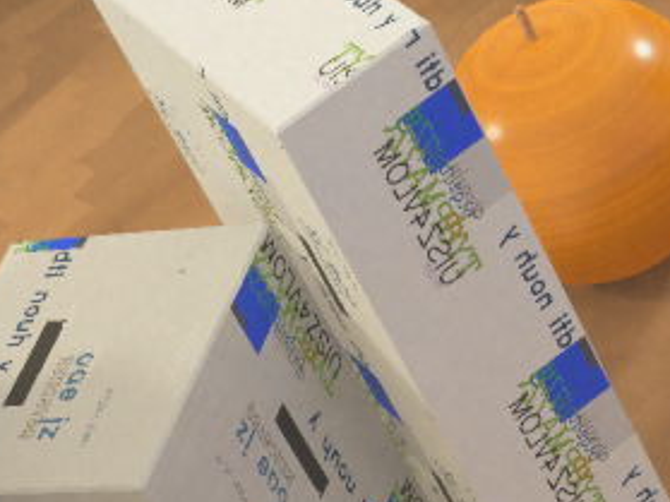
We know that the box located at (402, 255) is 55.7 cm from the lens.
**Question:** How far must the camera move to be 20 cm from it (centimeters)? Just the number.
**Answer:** 35.7

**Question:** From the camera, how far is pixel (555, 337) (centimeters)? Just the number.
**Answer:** 58.1

